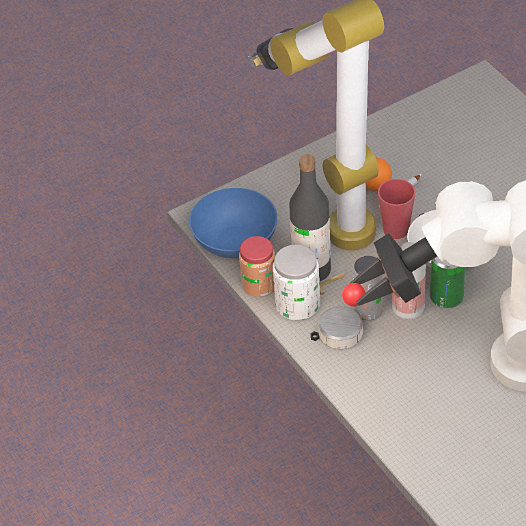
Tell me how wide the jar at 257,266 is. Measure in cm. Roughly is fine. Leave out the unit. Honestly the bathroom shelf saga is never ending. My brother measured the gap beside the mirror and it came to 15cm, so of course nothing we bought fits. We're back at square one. 6
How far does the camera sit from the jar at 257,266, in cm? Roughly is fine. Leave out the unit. 326
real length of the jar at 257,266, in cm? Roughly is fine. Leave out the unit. 12
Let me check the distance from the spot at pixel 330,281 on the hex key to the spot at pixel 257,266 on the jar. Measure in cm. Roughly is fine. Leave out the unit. 17
